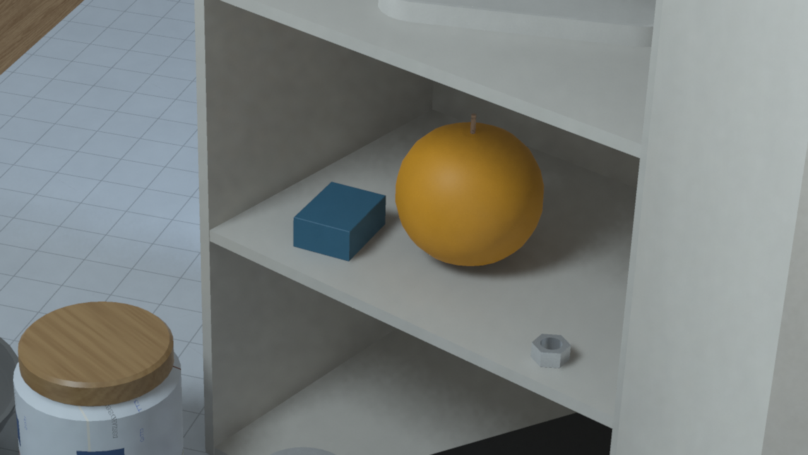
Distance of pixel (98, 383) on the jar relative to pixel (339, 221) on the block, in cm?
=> 14.7
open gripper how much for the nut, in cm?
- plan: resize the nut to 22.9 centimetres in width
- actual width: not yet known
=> 1.8
